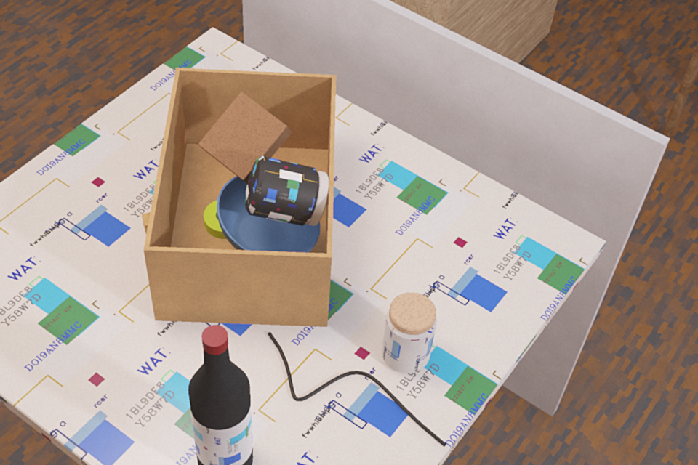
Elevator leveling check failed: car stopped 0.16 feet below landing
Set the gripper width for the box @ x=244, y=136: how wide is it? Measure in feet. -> 0.3
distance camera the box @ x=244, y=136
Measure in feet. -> 5.1
